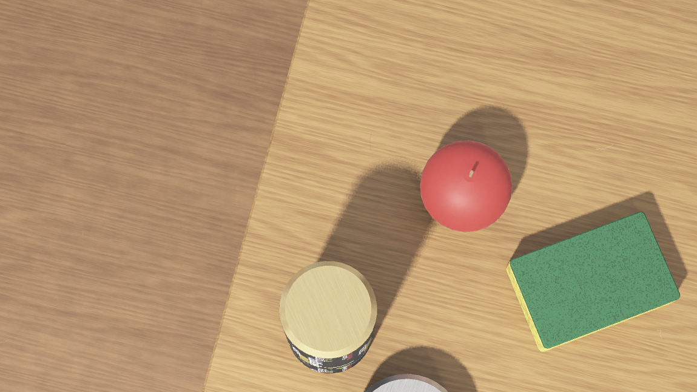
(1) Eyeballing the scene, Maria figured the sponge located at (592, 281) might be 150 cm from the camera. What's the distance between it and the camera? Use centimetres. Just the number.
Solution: 90.1
